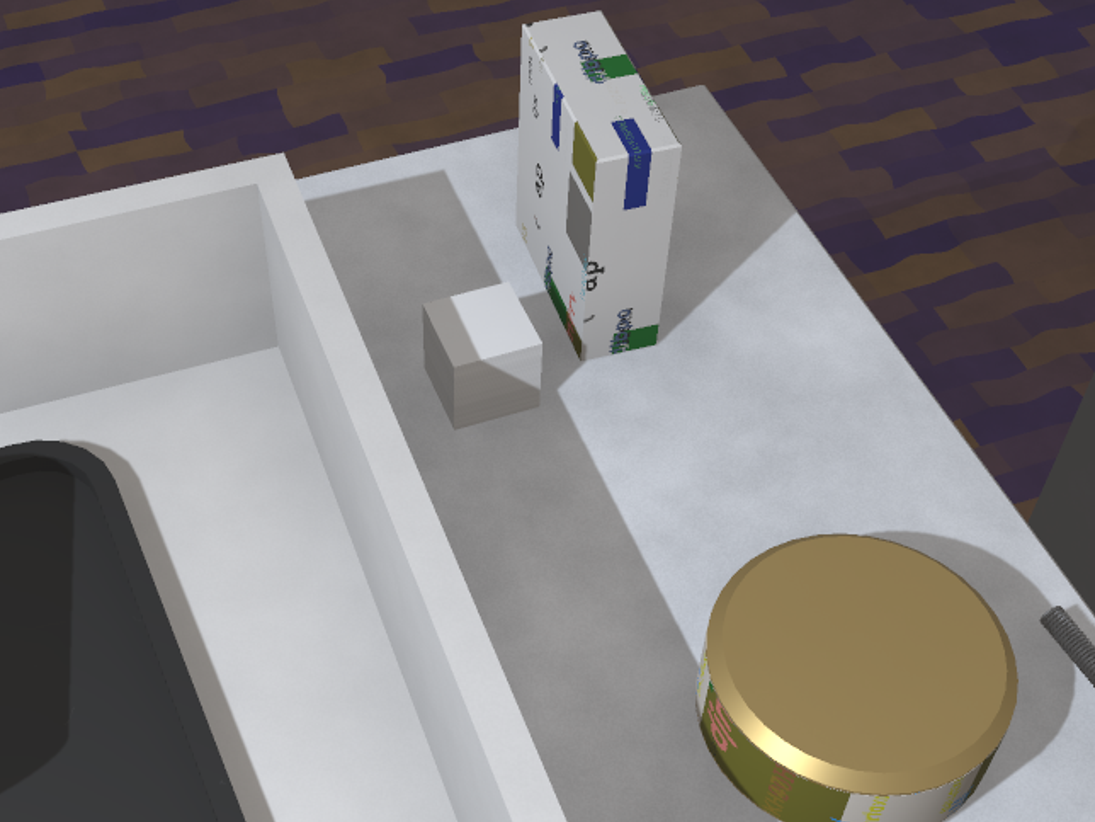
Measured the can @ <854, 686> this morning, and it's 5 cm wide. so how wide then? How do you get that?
Actual size ≈ 5.0 cm (from the question)
So the width is 5.0 cm.
